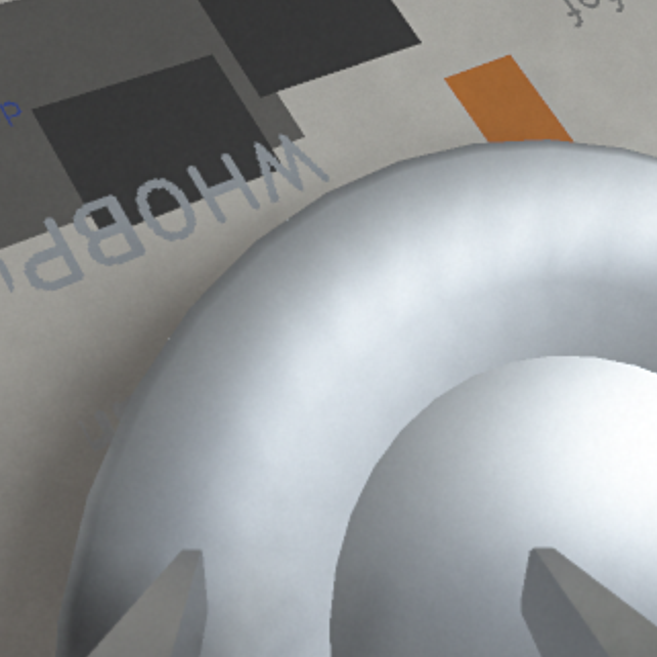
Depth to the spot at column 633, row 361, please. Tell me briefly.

The z-distance from the camera to the spot at column 633, row 361 is 0.162m.

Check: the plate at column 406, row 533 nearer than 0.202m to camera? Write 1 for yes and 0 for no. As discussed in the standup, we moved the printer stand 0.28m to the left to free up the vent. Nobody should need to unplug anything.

1

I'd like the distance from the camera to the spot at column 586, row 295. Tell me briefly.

The spot at column 586, row 295 has a depth from the camera of 0.161m.

